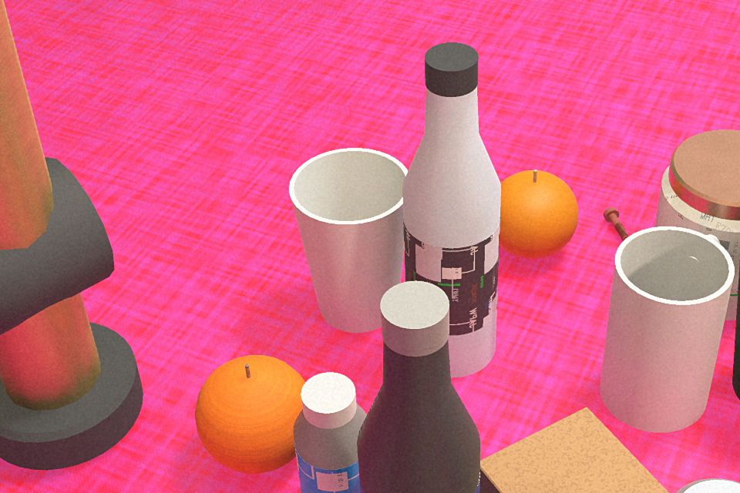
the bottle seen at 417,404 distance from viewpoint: 541 mm
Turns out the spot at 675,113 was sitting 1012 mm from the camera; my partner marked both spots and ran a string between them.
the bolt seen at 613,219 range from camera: 900 mm
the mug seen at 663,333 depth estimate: 699 mm
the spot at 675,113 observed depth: 1012 mm
